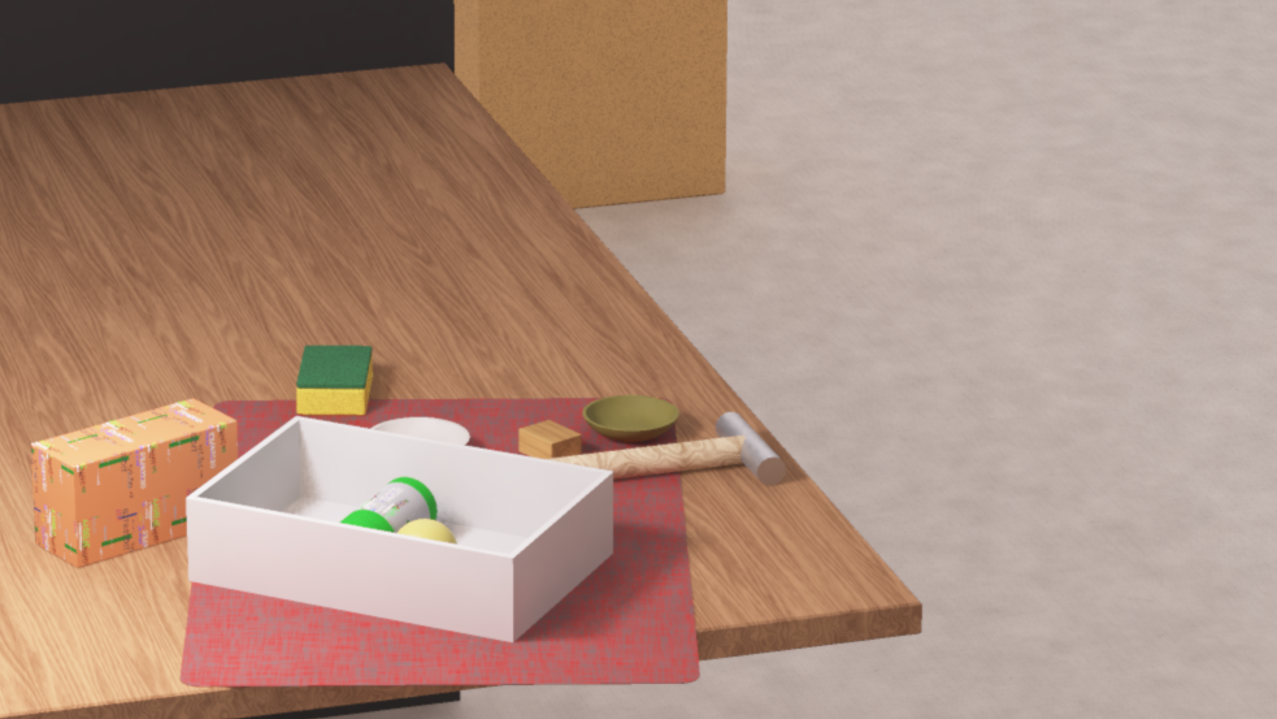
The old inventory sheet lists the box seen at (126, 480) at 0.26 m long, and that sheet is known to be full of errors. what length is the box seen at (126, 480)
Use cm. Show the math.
Depth ≈ 435.5 cm
Endpoints: (34, 511), (237, 454)
Size in pixels = √((237 - 34)² + (511 - 454)²) = 211 px
Focal length ≈ 5120 px
Actual size = depth · size in pixels / focal length = 435.5 · 211 / 5120 = 17.9 cm
